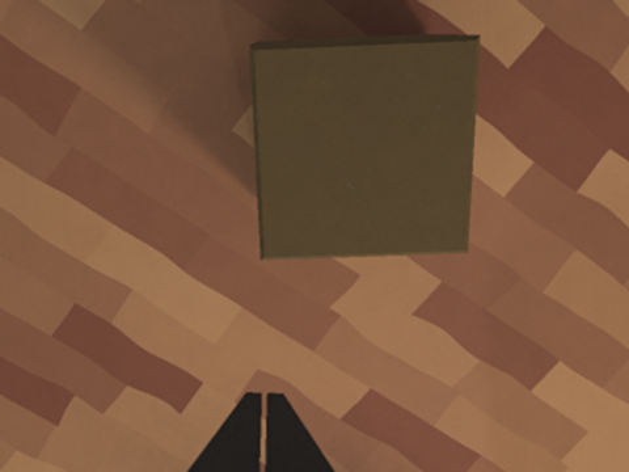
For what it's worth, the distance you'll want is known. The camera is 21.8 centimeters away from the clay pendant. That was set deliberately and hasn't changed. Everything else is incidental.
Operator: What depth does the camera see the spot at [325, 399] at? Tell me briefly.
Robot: I'd estimate 25.1 centimeters.
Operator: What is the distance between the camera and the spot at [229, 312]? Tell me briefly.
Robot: Close to 23.7 centimeters.
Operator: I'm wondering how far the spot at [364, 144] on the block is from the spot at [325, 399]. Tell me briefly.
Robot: Roughly 12.5 centimeters in a straight line.
